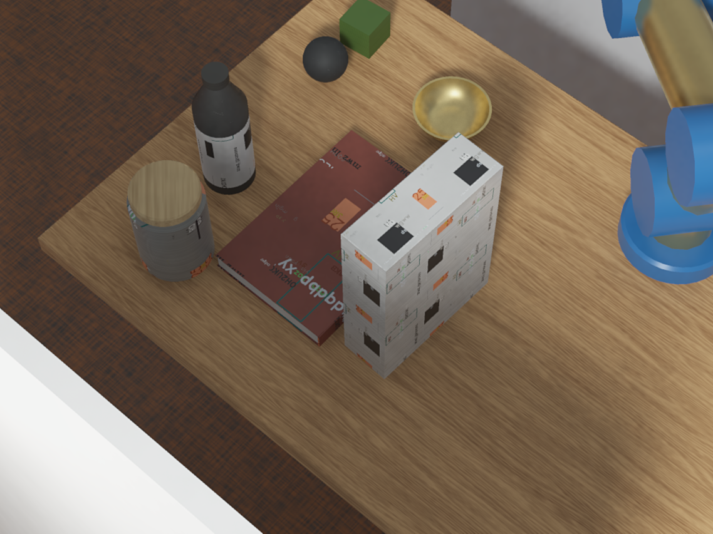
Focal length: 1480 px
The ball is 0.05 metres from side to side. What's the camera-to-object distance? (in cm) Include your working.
Real size = 5.0 cm (given)
Endpoints: (302, 59), (348, 59)
Size in pixels = 348 - 302 = 46 px
Distance from the camera = focal length * real size / size in pixels = 1480 * 5.0 / 46 = 160.9 cm
